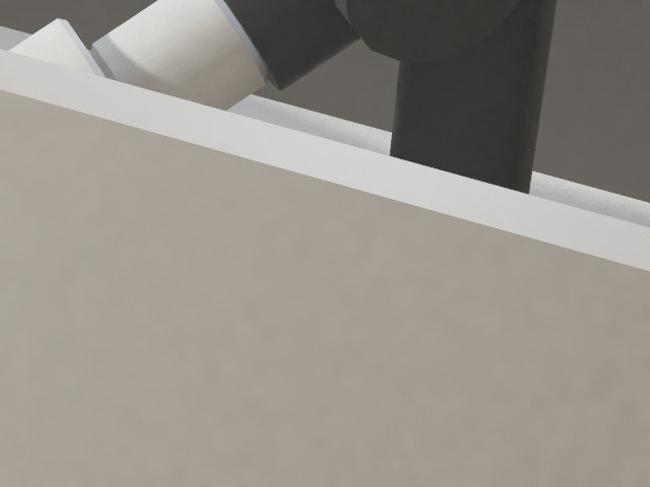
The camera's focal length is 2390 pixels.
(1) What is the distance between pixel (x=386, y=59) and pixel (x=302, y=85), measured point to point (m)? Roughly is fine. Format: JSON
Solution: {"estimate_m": 0.16}
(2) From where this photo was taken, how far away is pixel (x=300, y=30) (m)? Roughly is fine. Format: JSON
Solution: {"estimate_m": 0.86}
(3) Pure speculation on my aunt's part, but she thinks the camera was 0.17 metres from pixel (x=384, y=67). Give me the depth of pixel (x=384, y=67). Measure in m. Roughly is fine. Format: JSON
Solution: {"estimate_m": 3.51}
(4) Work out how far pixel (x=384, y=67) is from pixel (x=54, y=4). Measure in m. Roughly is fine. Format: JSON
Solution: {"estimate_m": 0.51}
